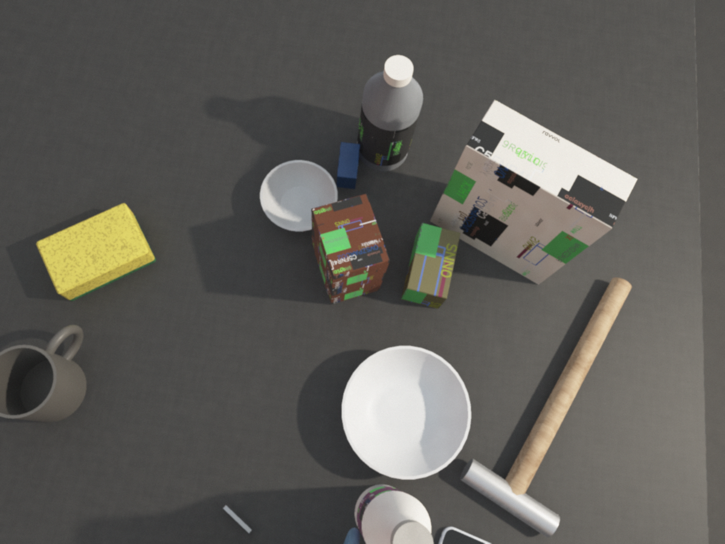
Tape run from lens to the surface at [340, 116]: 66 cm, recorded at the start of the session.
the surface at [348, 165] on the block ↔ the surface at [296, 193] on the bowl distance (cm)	6.2
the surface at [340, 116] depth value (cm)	66
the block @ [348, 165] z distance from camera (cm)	61.5
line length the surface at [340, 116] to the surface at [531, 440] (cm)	38.8
